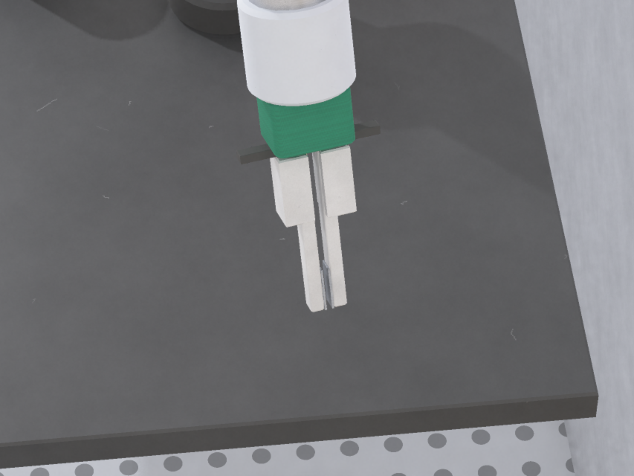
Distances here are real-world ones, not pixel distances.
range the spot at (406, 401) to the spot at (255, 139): 0.27 m.
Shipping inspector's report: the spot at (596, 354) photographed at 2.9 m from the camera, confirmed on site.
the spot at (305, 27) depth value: 1.68 m.
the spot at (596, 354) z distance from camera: 2.9 m.
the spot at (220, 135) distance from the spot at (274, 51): 0.48 m.
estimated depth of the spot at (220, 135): 2.17 m.
